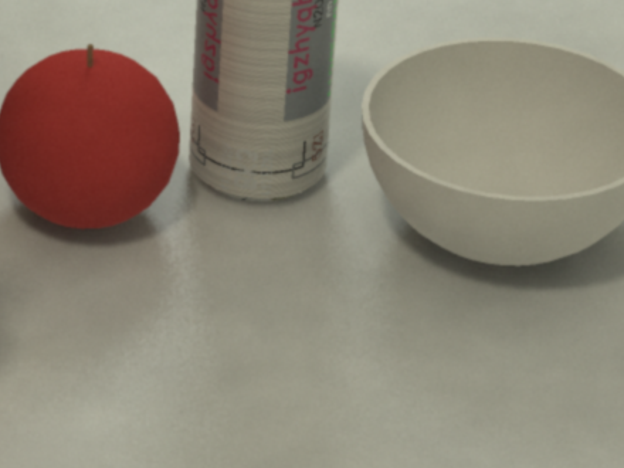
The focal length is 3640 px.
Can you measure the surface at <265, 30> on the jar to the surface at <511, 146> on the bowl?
About 0.14 m.
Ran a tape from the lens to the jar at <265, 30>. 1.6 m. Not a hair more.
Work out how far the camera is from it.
1.6 m, as you mentioned.
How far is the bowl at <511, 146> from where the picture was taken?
1.68 m.
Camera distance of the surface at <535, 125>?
The camera is 1.68 m from the surface at <535, 125>.
